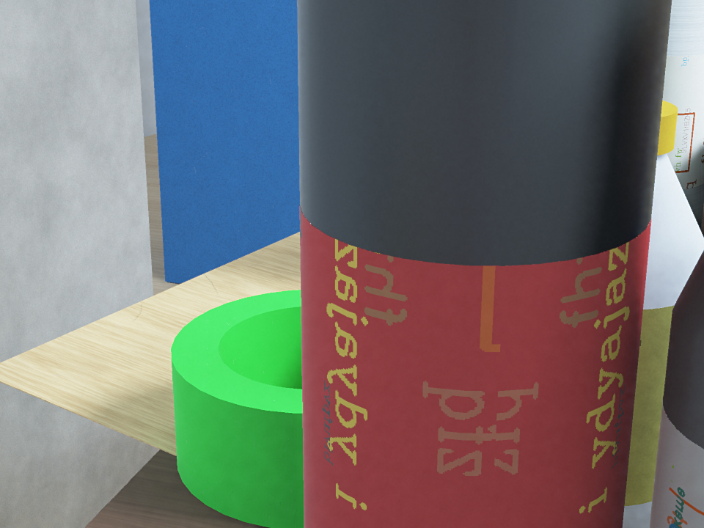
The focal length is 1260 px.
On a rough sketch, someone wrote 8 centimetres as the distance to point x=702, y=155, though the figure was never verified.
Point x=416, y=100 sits 27 centimetres from the camera.
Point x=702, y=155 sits 70 centimetres from the camera.
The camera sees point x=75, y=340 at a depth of 60 centimetres.
